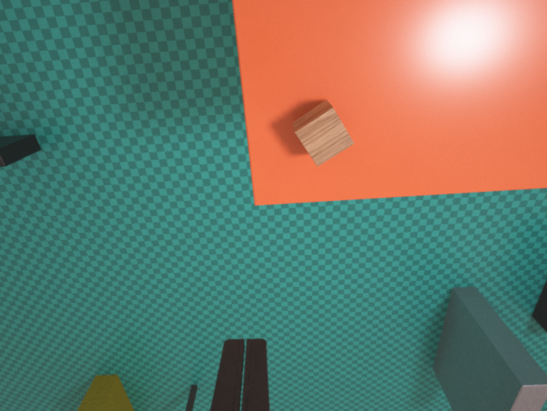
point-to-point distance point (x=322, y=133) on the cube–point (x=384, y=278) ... 157.9 cm.
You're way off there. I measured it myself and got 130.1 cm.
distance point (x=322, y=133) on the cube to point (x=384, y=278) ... 130.1 cm.
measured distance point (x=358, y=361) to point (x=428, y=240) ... 82.3 cm.
